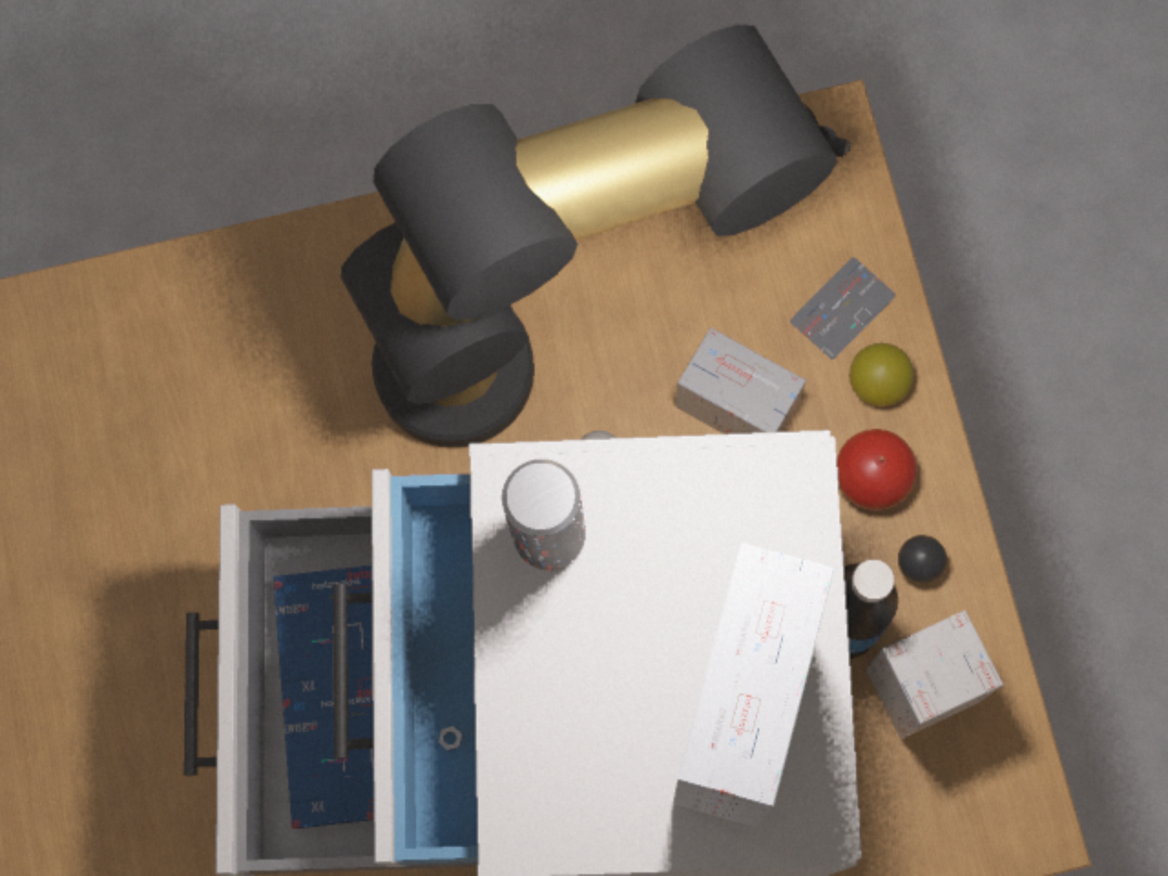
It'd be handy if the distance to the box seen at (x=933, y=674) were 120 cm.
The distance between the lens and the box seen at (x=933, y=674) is 163 cm.
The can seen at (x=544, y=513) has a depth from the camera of 135 cm.
